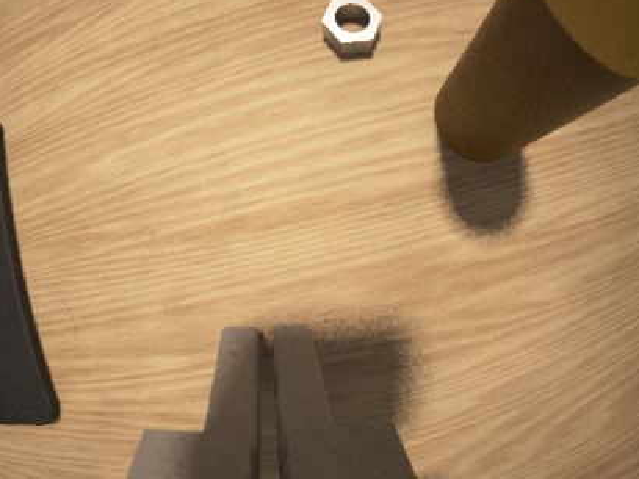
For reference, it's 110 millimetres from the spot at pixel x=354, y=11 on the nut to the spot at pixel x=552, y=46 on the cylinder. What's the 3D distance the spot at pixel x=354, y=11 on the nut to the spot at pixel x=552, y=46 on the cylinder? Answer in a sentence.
The spot at pixel x=354, y=11 on the nut and the spot at pixel x=552, y=46 on the cylinder are 110 millimetres apart.

